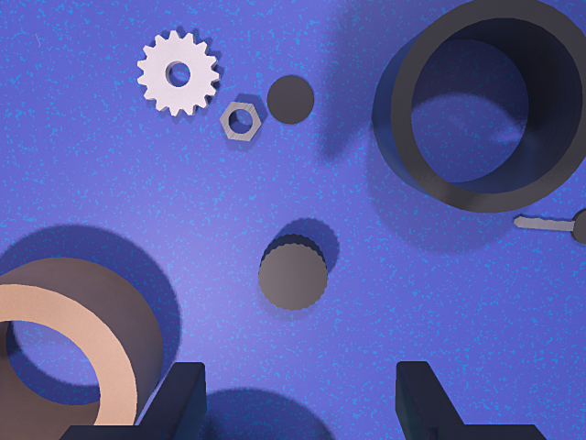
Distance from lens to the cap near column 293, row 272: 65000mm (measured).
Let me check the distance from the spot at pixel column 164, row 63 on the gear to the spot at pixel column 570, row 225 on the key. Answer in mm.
239mm
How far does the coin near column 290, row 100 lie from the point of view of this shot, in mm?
250mm
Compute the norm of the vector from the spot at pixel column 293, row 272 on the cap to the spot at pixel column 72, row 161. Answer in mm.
137mm
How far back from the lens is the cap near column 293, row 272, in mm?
65000mm can't be right. It looks like about 246mm.
